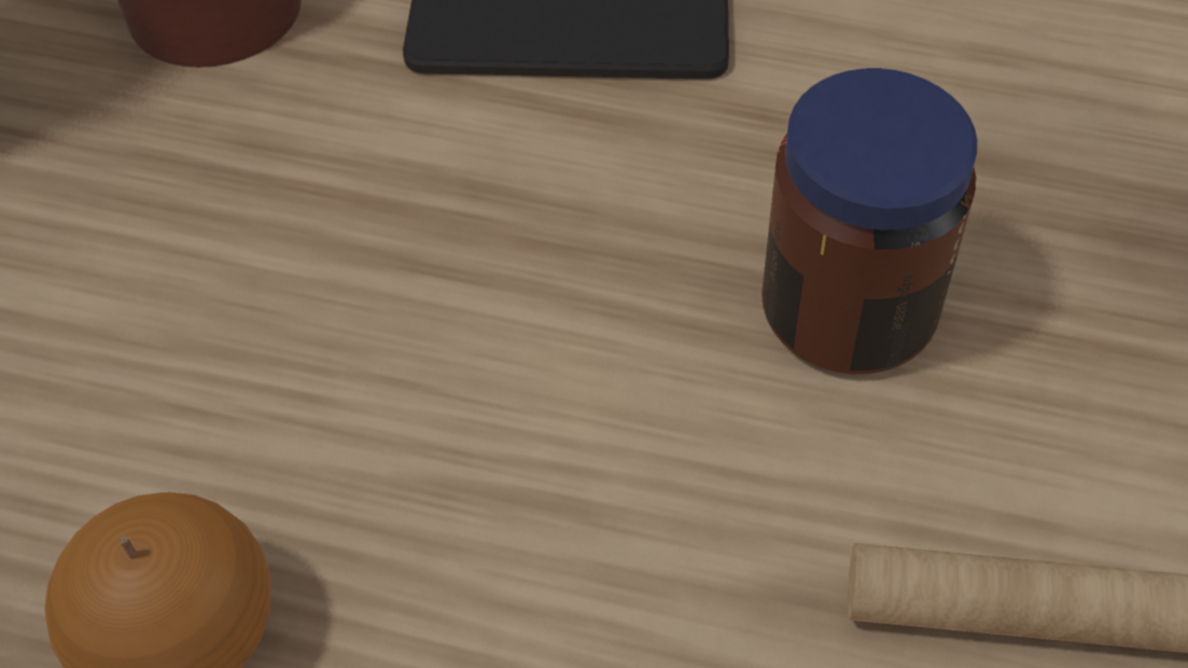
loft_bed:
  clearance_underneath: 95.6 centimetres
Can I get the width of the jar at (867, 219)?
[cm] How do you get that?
Depth ≈ 48.8 cm
Endpoints: (770, 210), (963, 231)
Size in pixels = √((963 - 770)² + (231 - 210)²) = 194 px
Focal length ≈ 1430 px
Actual size = depth · size in pixels / focal length = 48.8 · 194 / 1430 = 6.6 cm
